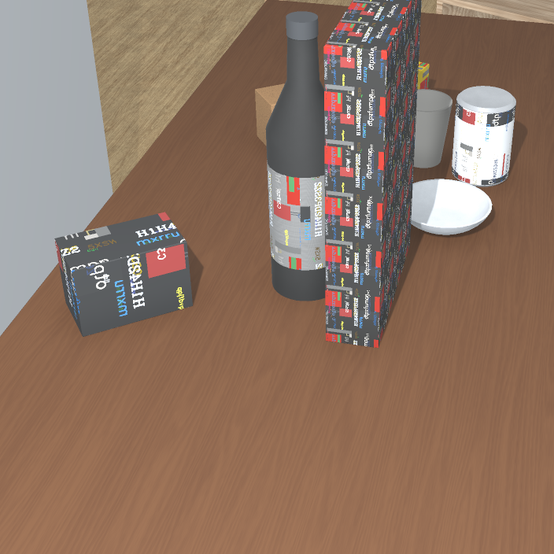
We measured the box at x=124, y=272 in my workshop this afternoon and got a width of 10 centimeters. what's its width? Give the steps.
Actual size ~ 10.0 cm (as stated)
Answer: 10.0 cm
